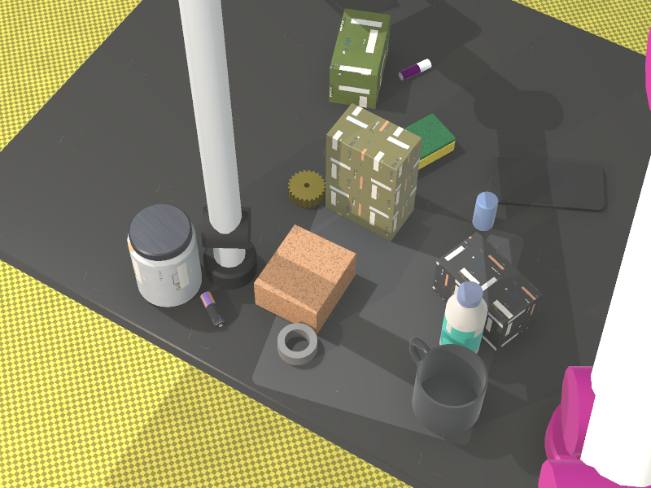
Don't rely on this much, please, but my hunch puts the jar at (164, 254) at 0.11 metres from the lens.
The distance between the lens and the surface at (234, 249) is 1.52 metres.
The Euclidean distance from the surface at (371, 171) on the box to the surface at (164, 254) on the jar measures 0.28 metres.
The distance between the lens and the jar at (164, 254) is 1.45 metres.
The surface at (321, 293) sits 1.51 metres from the camera.
